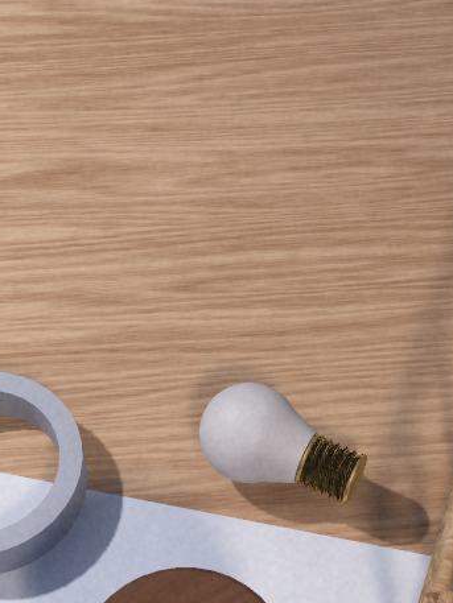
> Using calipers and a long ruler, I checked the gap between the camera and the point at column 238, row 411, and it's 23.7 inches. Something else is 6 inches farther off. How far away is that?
29.7 inches
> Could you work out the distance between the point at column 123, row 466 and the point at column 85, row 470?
0.9 inches
